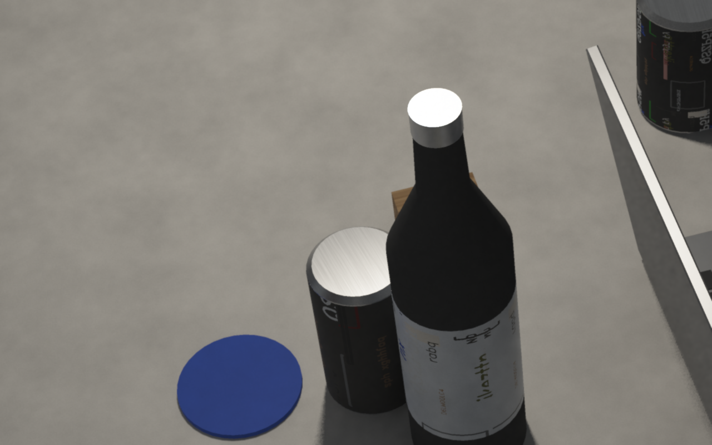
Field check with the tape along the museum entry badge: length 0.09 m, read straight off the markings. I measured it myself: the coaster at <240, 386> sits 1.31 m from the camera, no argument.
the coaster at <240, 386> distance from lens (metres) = 1.31
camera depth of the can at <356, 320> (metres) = 1.22
